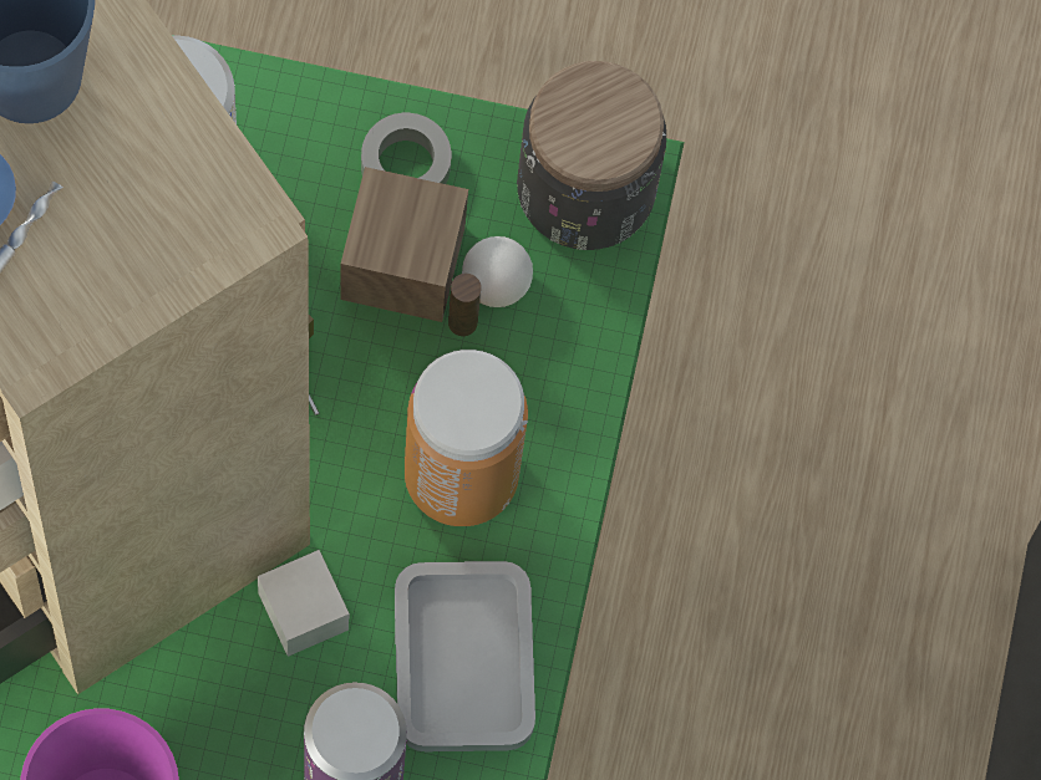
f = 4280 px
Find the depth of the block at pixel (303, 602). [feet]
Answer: 7.6 feet
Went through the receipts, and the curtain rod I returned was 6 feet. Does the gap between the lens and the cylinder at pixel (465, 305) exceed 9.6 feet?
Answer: No
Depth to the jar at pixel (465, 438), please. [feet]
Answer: 7.4 feet
